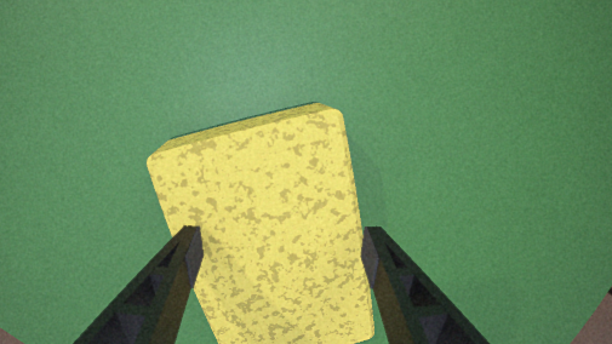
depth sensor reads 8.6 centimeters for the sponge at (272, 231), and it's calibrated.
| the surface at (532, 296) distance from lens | 15.3 centimeters |
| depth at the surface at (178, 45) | 9.4 centimeters |
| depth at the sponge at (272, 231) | 8.6 centimeters |
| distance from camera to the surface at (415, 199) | 12.1 centimeters |
